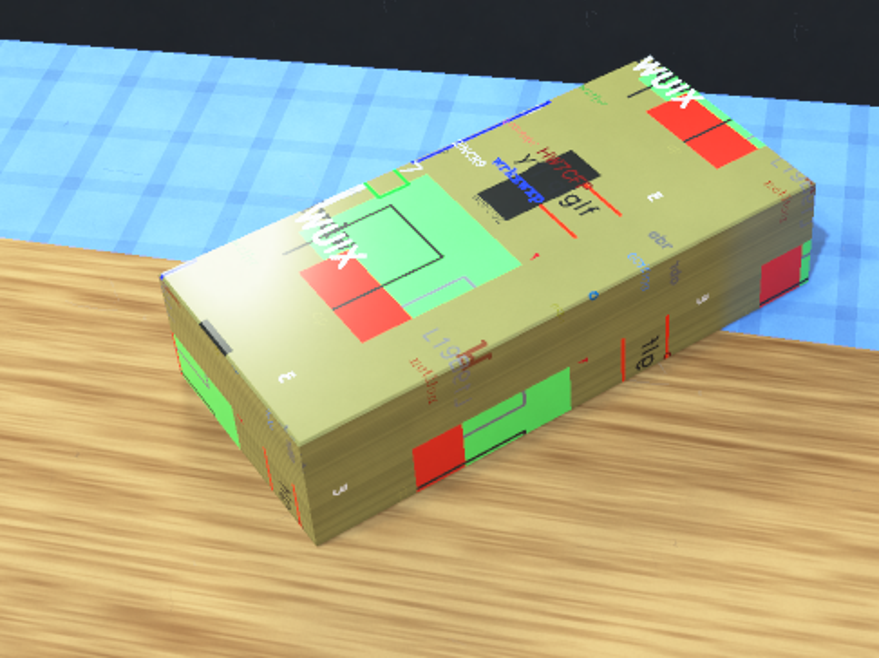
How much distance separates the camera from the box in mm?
About 536 millimeters

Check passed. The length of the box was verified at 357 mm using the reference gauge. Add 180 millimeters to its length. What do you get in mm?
537 millimeters

